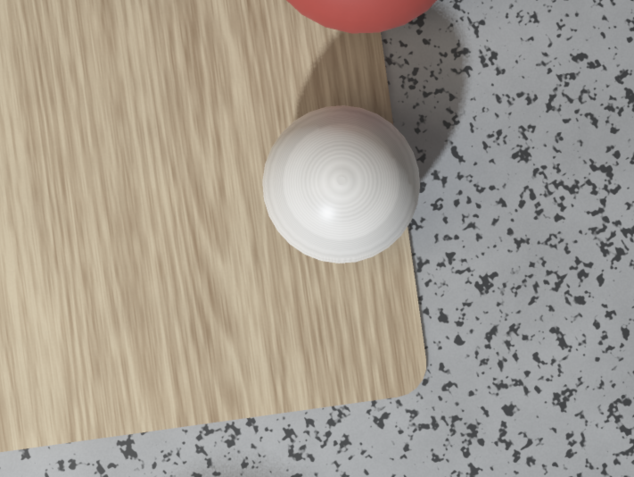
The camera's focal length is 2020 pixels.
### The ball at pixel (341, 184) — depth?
Roughly 70.1 centimeters.

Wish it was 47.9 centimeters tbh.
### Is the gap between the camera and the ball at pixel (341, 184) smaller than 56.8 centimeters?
No.

